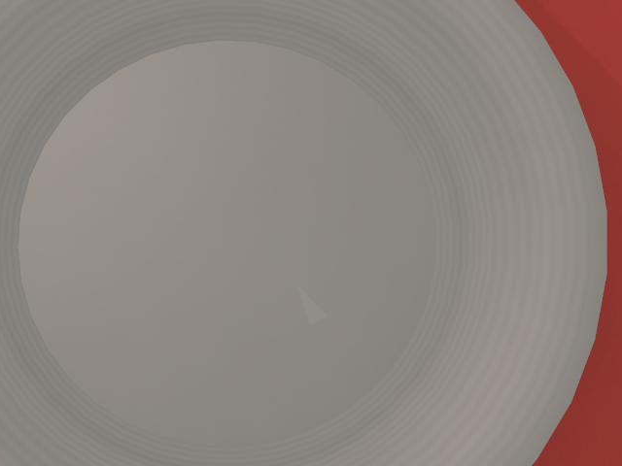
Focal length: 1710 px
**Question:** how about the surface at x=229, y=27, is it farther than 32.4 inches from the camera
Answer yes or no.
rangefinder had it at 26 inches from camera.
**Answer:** No.

